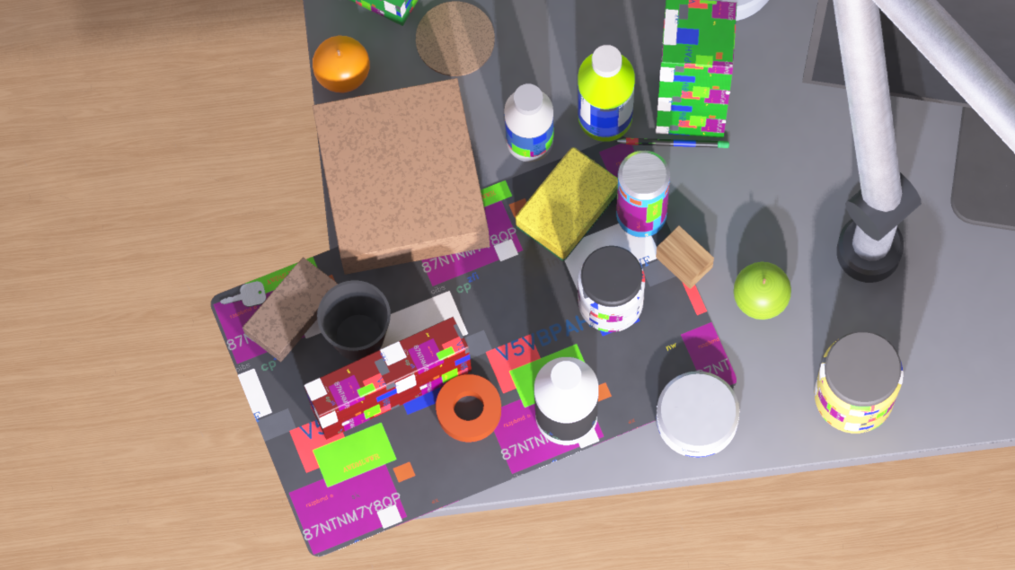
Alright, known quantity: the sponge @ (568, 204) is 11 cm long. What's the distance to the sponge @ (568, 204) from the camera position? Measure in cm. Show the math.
Real span = 11.0 cm (your figure)
Edge pixels: (537, 242), (598, 165)
Apparent span = √((598 - 537)² + (242 - 165)²) = 98 px
Focal length ≈ 3130 px
Distance = focal length · real span / apparent span = 3130 · 11.0 / 98 = 351.3 cm
